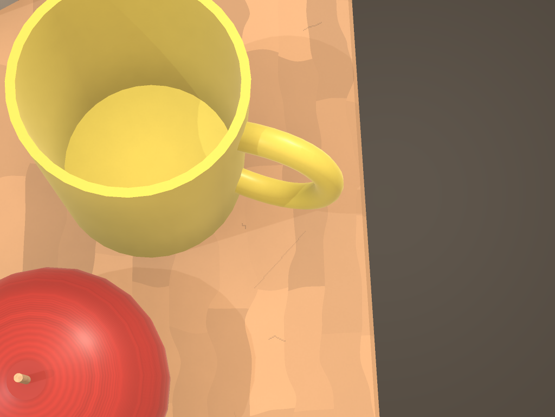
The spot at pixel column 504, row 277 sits 1.052 m from the camera.
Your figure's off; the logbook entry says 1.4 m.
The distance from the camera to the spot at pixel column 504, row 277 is 1.4 m.
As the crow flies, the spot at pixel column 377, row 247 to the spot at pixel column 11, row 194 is 1.004 m.
